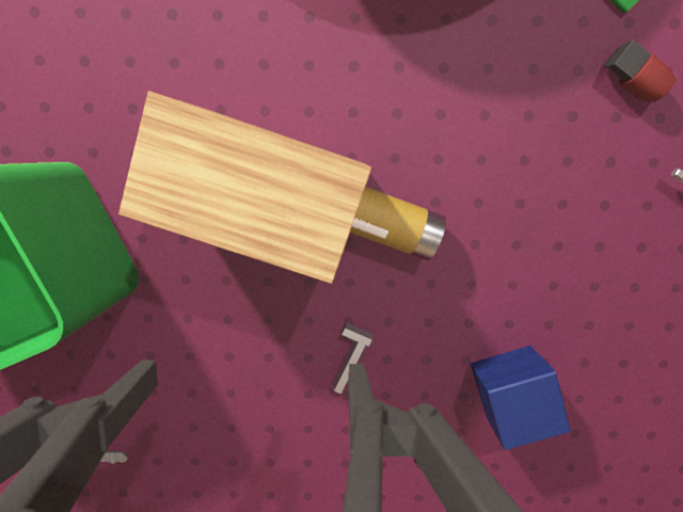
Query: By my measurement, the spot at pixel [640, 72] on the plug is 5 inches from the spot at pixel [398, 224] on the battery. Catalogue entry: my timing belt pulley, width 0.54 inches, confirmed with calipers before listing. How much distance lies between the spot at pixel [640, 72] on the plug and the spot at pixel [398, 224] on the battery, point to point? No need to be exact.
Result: 5 inches
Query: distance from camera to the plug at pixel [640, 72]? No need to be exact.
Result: 9 inches
